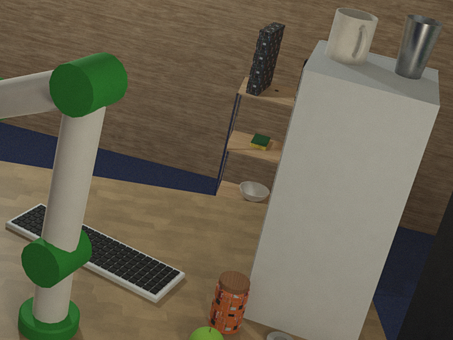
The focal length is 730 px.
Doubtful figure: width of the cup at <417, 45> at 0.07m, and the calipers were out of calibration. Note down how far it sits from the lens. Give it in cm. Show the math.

True span ≈ 6.2 cm
Edges: (400, 44), (432, 50)
Apparent span = √((432 - 400)² + (50 - 44)²) = 33 px
Depth = focal length · true span / apparent span = 730 · 6.2 / 33 = 137.2 cm
